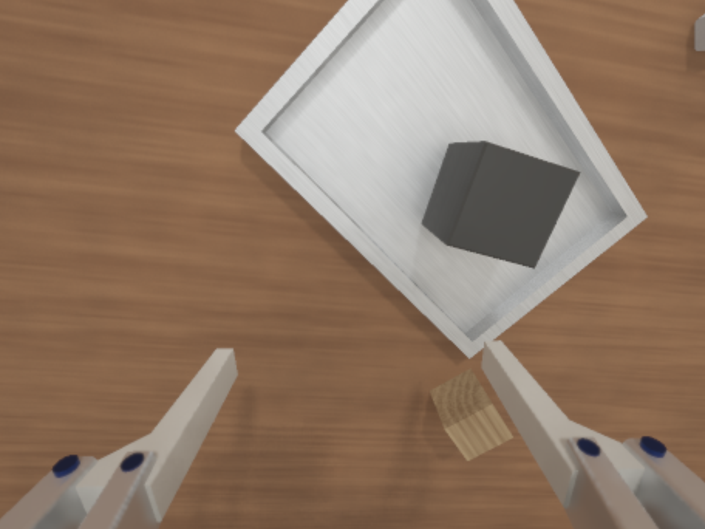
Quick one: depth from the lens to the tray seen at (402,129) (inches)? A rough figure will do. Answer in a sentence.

The distance between the lens and the tray seen at (402,129) is 6 inches.

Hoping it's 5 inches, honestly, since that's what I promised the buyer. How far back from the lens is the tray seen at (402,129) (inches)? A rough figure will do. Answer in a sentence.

Seen from the camera, the tray seen at (402,129) lies at a depth of 6 inches.

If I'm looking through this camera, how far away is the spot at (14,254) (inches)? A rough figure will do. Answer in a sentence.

The depth at the spot at (14,254) is 6 inches.

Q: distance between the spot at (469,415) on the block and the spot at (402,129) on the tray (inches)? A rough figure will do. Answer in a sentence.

Taking depth into account, the spot at (469,415) on the block and the spot at (402,129) on the tray are 6 inches apart.

